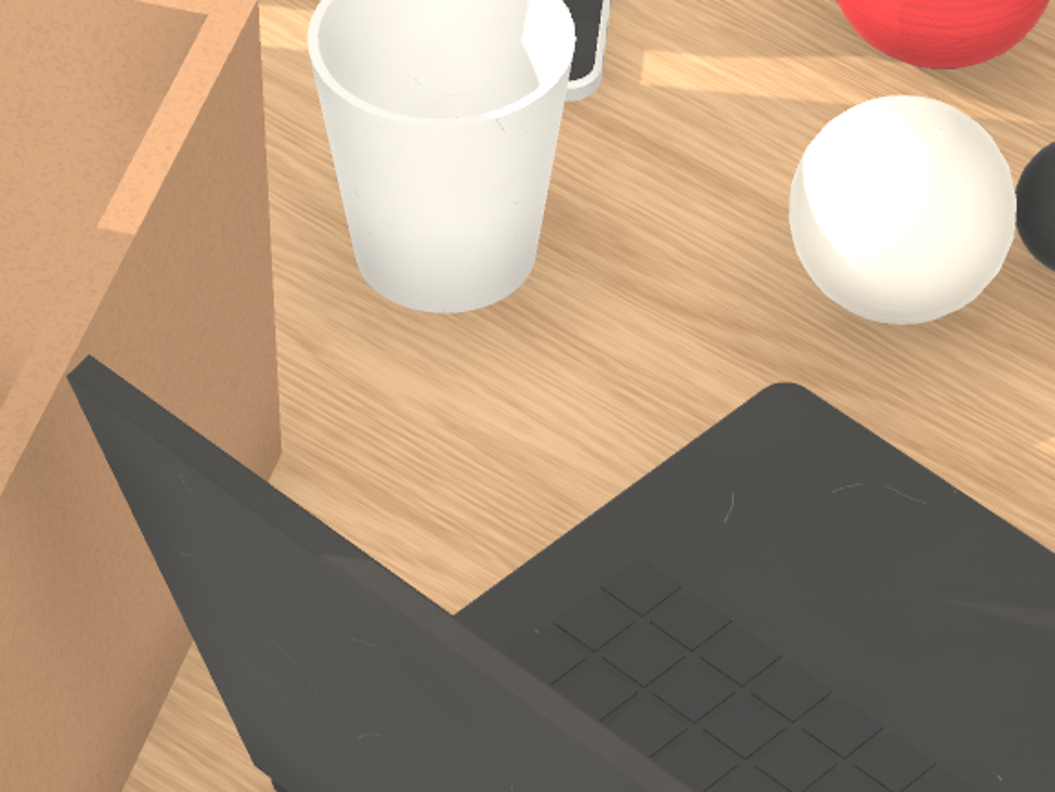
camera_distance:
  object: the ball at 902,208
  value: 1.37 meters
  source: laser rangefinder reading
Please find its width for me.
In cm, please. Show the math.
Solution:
Distance from the camera = 137.0 cm, as given
Edges: (821, 290), (983, 129)
Apparent span = √((983 − 821)² + (290 − 129)²) = 228 px
Focal length ≈ 5480 px
Actual span = distance from the camera × apparent span / focal length = 137.0 × 228 / 5480 = 5.7 cm
